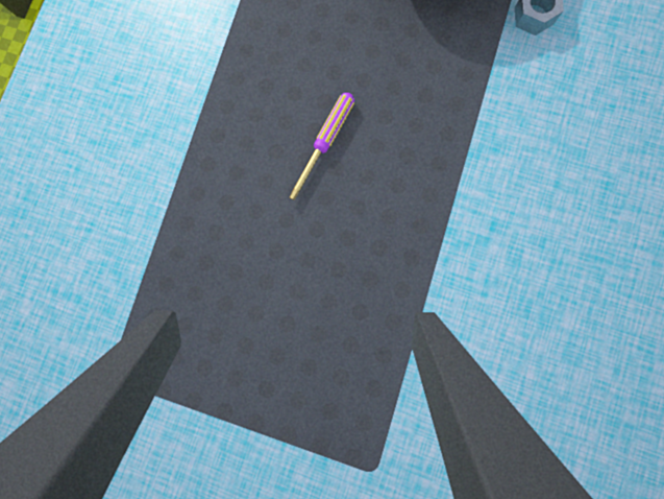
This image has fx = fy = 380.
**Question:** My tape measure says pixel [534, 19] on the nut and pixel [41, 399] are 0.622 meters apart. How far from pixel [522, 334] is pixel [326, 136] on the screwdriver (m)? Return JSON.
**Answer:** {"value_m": 0.269}

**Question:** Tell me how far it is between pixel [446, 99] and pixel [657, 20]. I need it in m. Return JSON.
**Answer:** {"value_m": 0.224}

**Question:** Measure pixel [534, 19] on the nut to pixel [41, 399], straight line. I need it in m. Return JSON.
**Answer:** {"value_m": 0.622}

